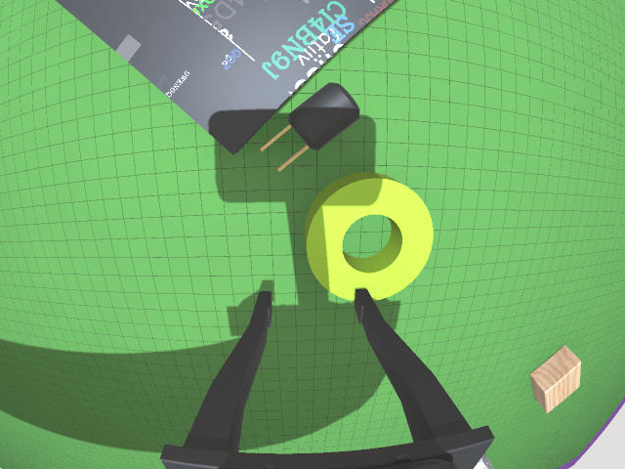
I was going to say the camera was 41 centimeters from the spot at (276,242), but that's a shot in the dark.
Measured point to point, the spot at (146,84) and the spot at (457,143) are 17.3 centimeters apart.
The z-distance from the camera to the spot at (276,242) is 17.4 centimeters.
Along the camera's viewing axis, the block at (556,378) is 21.8 centimeters out.
